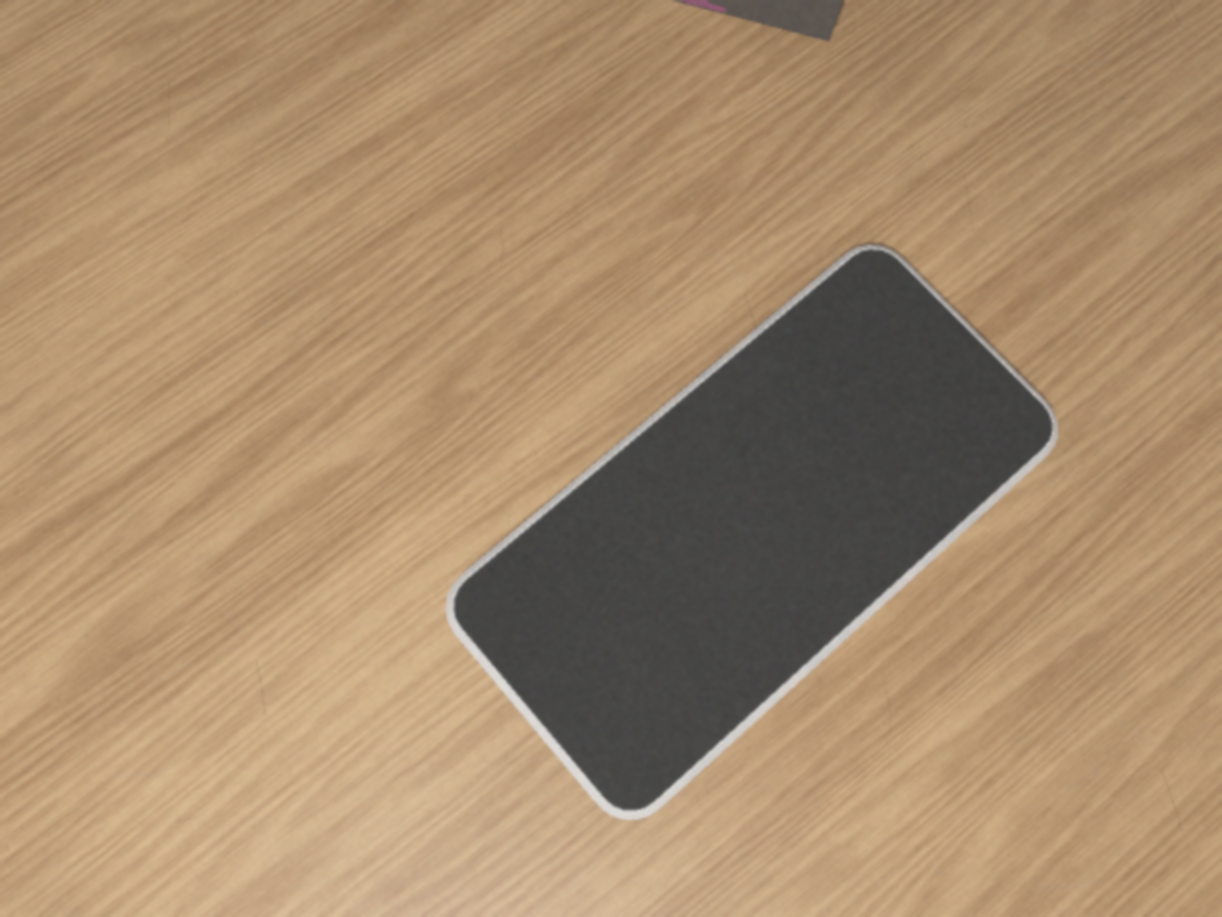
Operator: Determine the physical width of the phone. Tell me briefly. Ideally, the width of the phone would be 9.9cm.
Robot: Somewhere near 7.5cm.
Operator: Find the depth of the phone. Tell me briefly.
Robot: Somewhere near 32.8cm.
